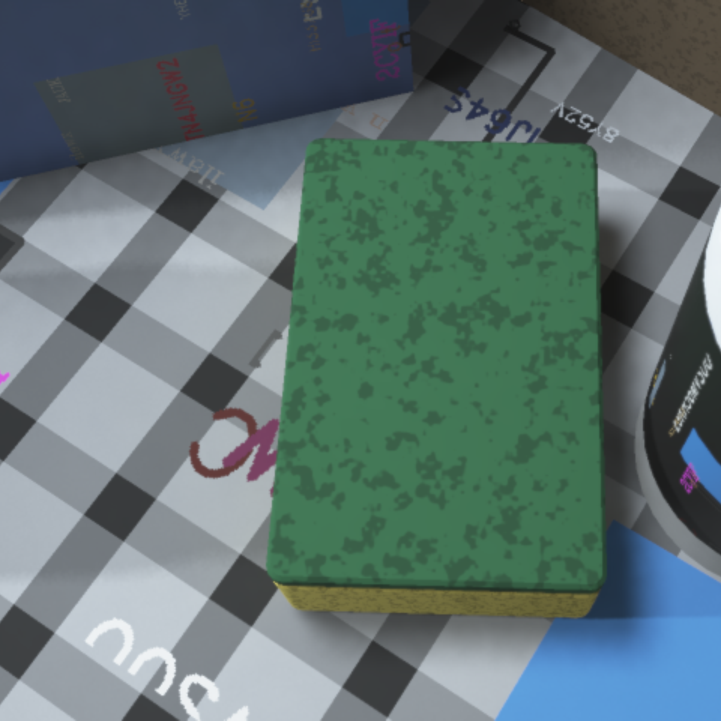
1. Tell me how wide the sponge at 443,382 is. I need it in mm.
roughly 70 mm
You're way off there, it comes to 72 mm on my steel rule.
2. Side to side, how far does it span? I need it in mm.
72 mm
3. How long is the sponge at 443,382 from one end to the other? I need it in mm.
roughly 115 mm
